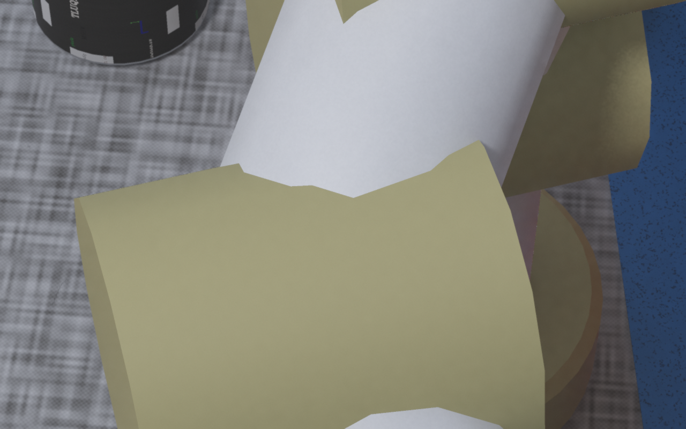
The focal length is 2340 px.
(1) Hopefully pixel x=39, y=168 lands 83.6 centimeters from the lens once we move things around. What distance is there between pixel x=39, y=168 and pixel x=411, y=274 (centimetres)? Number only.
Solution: 32.3
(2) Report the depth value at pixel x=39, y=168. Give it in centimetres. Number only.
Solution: 83.1
